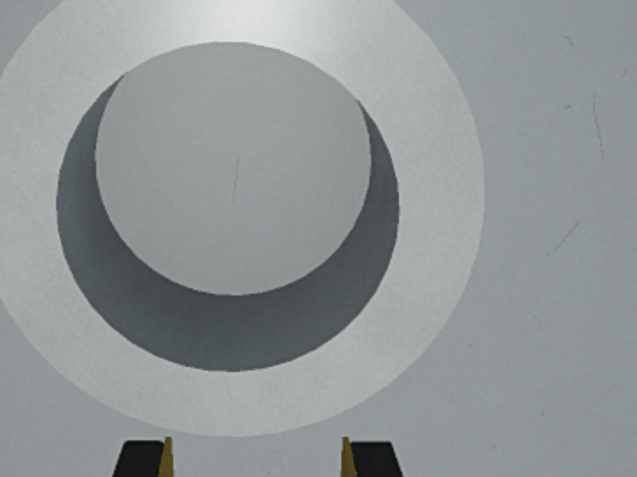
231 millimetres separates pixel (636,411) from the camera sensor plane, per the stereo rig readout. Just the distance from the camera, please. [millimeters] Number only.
231
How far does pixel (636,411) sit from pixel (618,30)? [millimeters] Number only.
103
